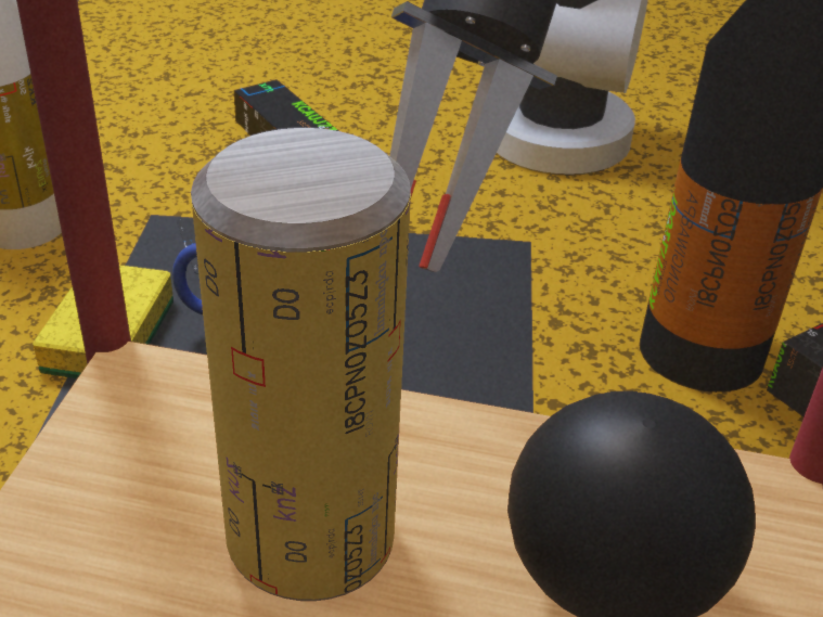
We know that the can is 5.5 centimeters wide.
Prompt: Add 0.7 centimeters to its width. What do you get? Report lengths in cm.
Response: 6.2 centimeters.

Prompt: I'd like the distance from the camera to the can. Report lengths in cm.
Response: Roughly 27.5 centimeters.

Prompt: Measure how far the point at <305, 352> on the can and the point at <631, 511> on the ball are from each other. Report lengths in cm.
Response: Roughly 10.2 centimeters.

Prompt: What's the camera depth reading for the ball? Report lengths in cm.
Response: Roughly 29.1 centimeters.

